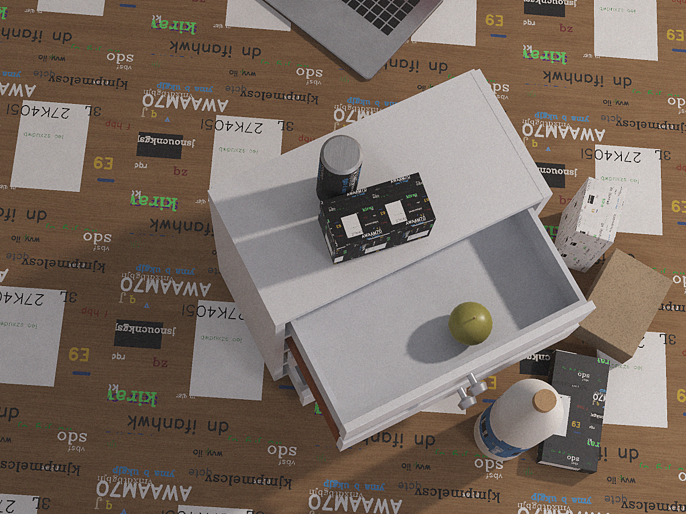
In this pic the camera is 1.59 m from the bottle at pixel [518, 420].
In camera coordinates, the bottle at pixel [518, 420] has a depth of 1.59 m.
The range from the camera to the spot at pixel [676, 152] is 2 m.
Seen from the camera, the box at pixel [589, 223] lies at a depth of 1.77 m.
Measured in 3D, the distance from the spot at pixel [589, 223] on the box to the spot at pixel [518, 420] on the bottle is 0.36 m.
